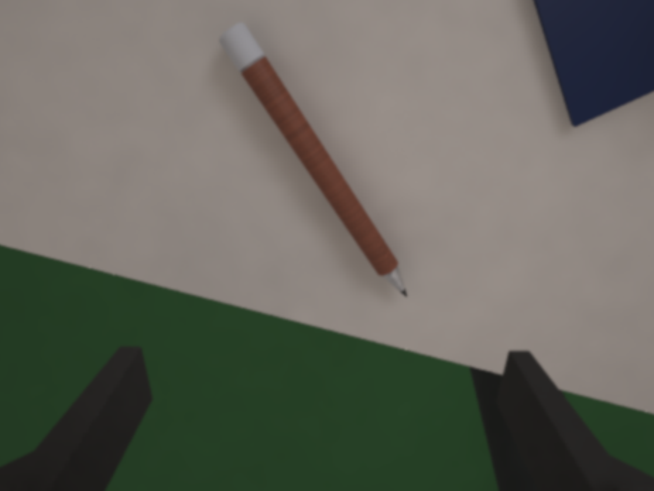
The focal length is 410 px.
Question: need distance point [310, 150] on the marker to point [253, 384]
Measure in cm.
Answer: Around 137.1 cm

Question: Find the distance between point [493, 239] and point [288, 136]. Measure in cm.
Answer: Around 11.1 cm

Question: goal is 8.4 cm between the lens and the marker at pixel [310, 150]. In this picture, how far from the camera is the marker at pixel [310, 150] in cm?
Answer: Around 17.6 cm

